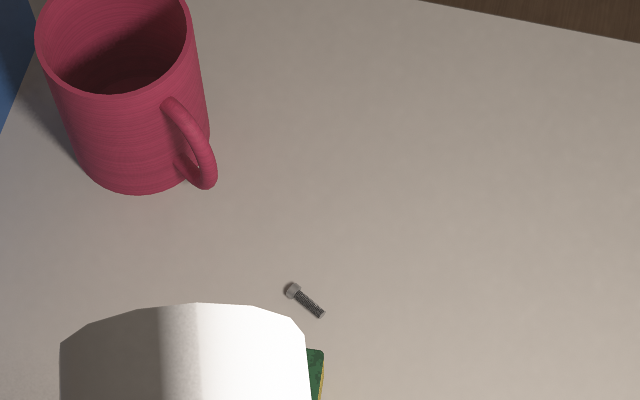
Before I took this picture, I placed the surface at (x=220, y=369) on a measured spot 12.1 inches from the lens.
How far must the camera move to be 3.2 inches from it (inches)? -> 8.9 inches
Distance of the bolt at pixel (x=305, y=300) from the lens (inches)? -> Roughly 28 inches
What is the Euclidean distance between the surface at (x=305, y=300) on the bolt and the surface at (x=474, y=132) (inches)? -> Roughly 6.1 inches
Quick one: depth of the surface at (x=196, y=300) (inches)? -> Roughly 28.3 inches
